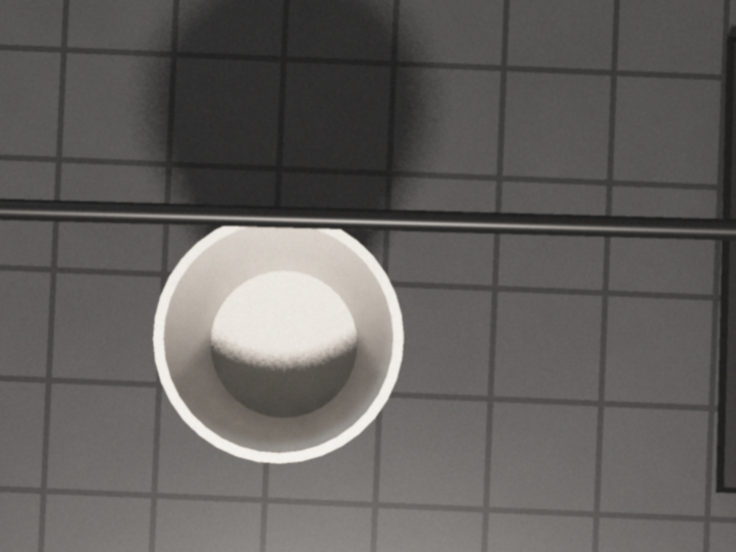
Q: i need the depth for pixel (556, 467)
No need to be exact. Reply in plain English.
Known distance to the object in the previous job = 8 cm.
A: Roughly 140 cm from the viewpoint.
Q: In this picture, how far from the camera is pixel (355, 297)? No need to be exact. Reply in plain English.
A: That's 127 cm.
